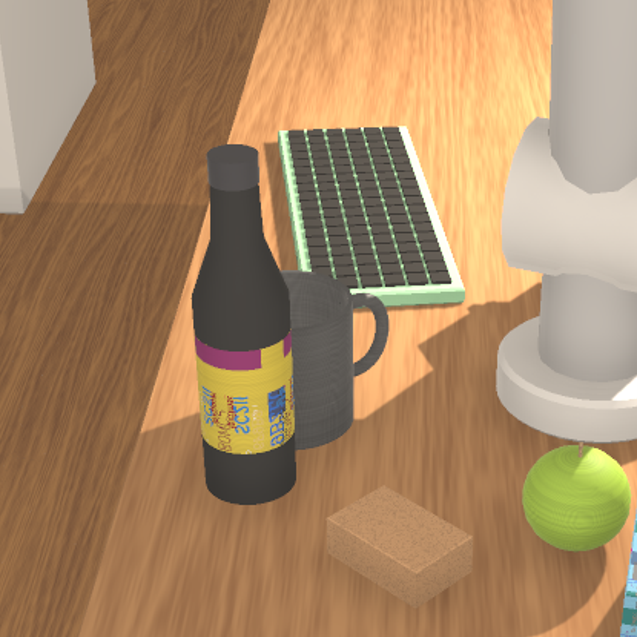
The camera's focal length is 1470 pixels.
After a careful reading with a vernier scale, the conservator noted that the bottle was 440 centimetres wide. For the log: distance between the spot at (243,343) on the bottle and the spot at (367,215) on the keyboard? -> That's roughly 43 centimetres.
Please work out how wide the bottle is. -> I think there's been a mix-up: it looks like 5.8 centimetres, not 440 centimetres.
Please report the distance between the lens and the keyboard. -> About 129.8 centimetres from the camera.
